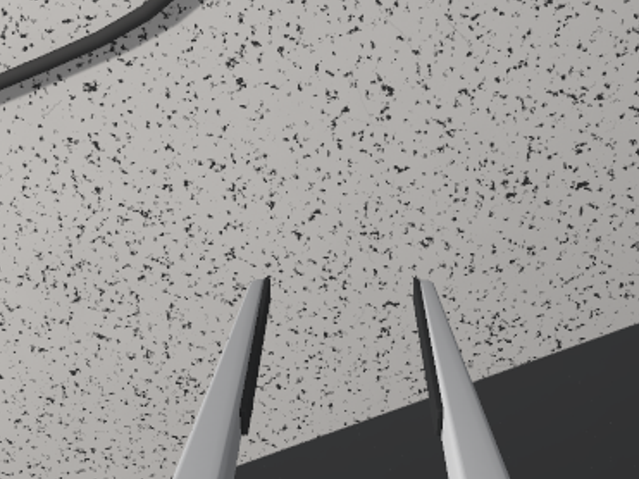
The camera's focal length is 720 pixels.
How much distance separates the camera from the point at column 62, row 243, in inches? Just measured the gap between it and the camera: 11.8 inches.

I'll go with the given 11.8 inches.

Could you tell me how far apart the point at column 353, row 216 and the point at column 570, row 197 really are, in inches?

Straight line: 3.4 inches.

